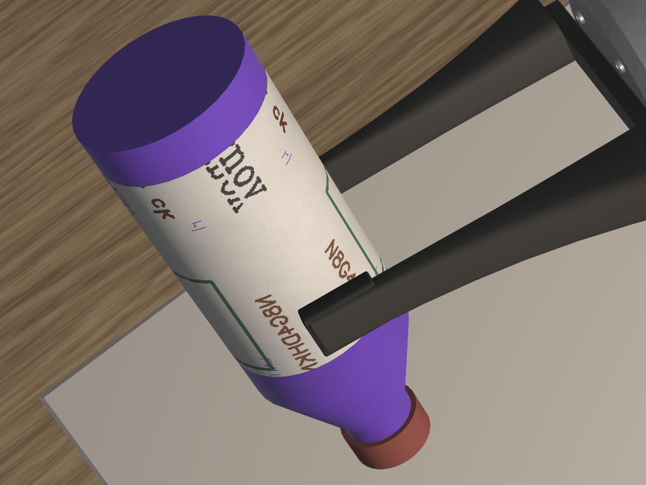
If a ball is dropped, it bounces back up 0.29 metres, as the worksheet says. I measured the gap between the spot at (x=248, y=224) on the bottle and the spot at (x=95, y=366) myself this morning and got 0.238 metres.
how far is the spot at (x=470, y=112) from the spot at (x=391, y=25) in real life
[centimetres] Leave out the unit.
77.6
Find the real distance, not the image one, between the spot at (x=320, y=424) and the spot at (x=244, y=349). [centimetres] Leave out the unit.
19.4
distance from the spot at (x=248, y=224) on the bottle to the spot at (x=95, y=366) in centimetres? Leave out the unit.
23.8
